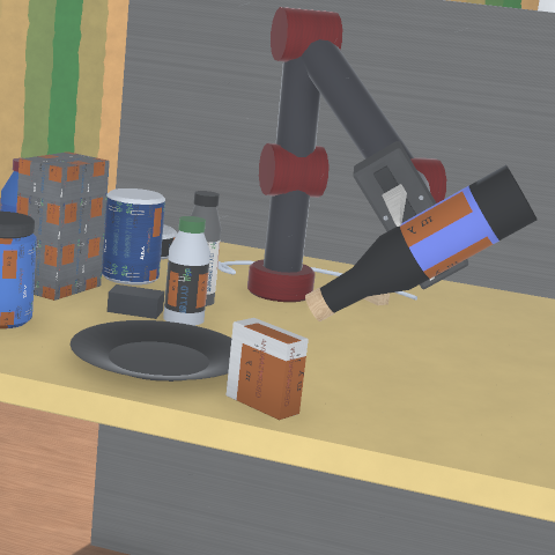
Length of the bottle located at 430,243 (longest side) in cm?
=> Roughly 23.1 centimetres.
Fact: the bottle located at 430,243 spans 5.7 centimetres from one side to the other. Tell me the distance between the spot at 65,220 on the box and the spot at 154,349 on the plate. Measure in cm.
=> It comes to 22.2 centimetres.
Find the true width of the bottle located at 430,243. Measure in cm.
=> 5.7 centimetres wide.
